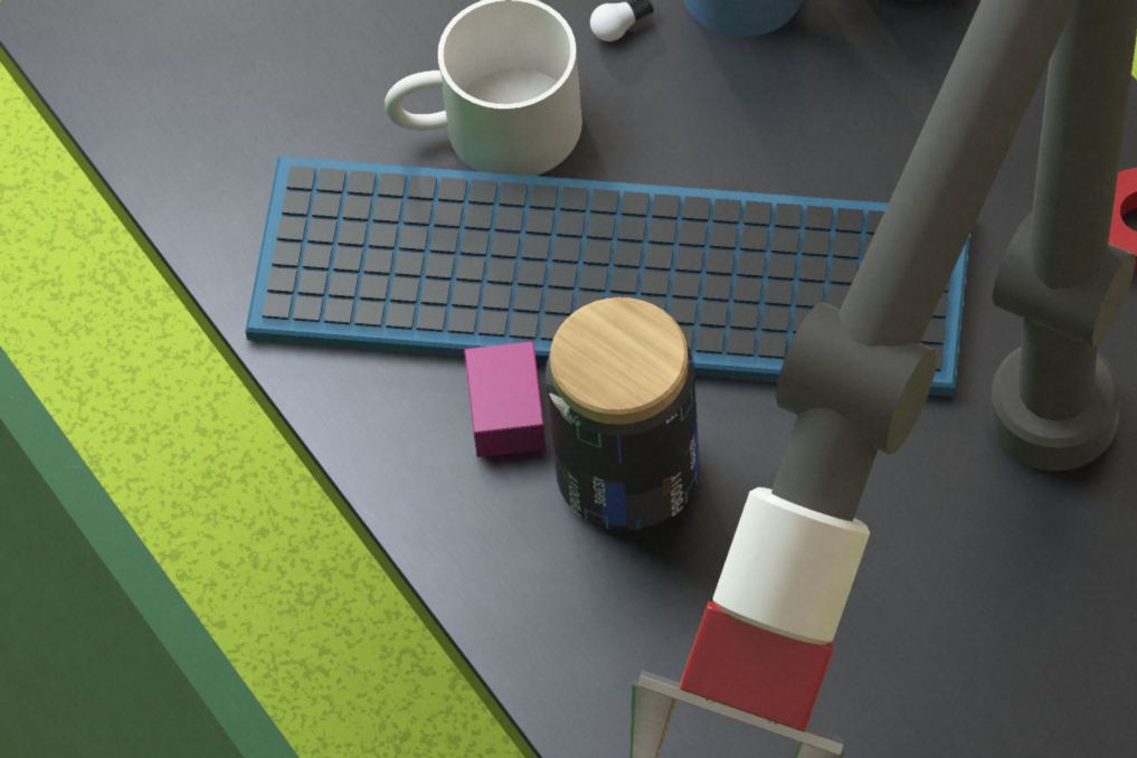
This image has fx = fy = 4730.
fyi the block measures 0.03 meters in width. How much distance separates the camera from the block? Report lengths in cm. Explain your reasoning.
Actual span = 3.0 cm (as stated)
Opposite edges: (471, 403), (539, 395)
Span in the image = sqrt((539 - 471)^2 + (403 - 395)^2) = 68 px
Depth = focal length * actual span / span in the image = 4730 * 3.0 / 68 = 208.7 cm
